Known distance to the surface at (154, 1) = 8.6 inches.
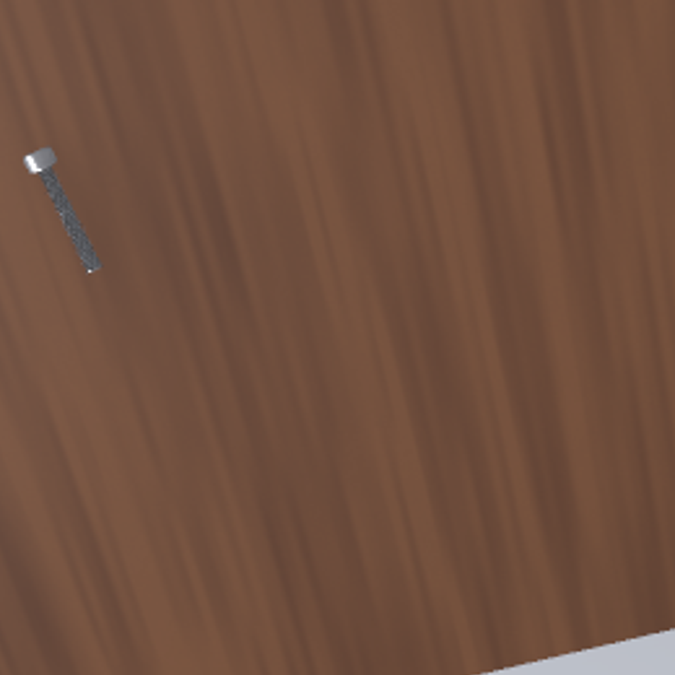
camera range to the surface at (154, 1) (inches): 8.6
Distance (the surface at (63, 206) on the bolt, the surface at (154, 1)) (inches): 1.7
